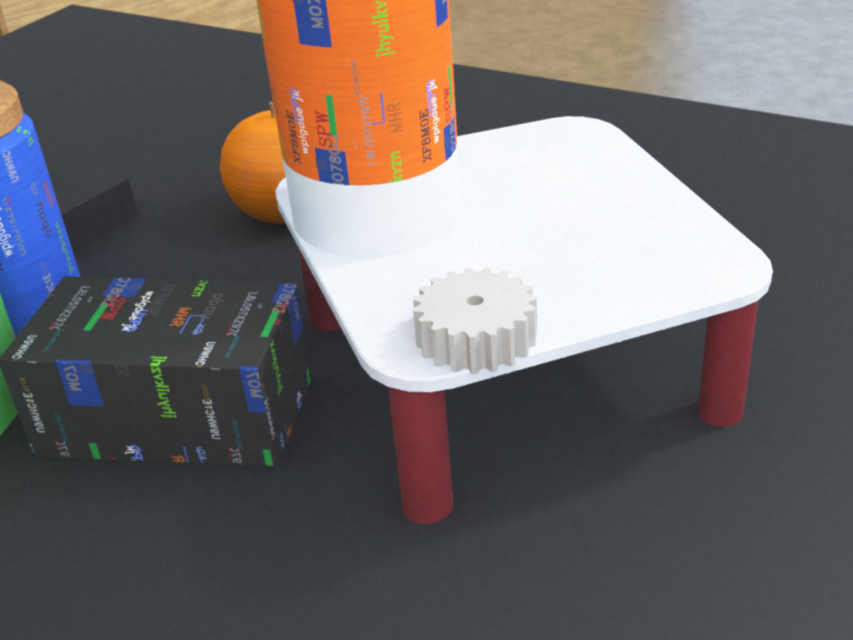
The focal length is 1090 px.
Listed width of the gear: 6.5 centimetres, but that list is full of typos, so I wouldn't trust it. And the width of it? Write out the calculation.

Distance ≈ 46.8 cm
Edges: (415, 322), (536, 319)
Span in the image = √((536 − 415)² + (322 − 319)²) = 121 px
True span = distance × span in the image / focal length = 46.8 × 121 / 1090 = 5.2 cm
